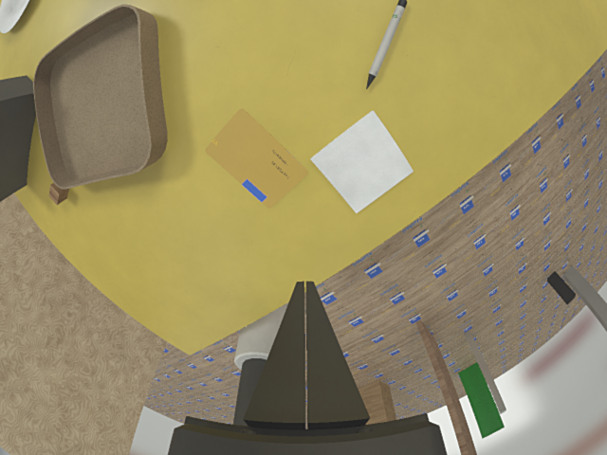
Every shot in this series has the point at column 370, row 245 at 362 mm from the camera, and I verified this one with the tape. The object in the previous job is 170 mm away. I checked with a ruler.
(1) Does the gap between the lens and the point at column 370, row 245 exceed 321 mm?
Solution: Yes
